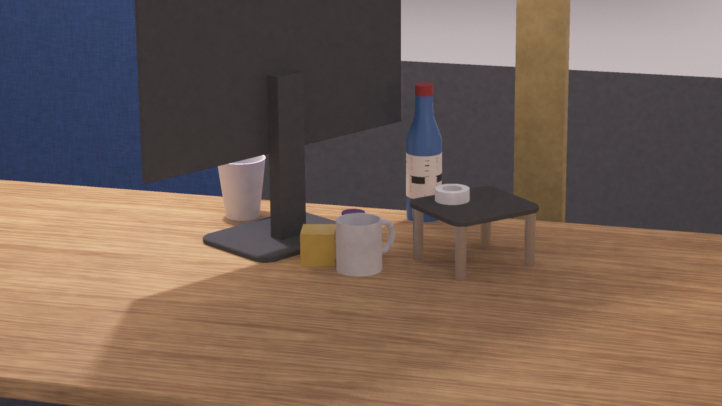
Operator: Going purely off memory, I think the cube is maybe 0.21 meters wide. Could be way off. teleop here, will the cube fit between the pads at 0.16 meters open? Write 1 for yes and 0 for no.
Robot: 1
